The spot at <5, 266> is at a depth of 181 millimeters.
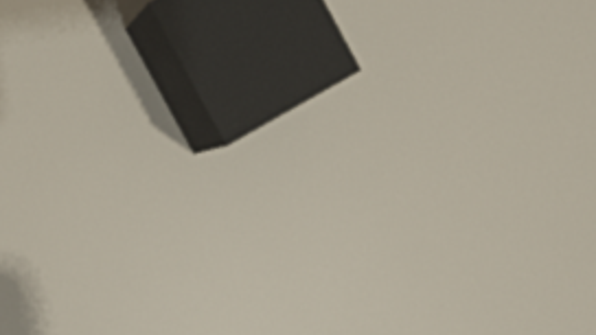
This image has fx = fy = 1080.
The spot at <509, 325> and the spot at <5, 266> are 94 millimeters apart.
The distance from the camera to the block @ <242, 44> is 169 millimeters.
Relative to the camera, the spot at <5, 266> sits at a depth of 181 millimeters.
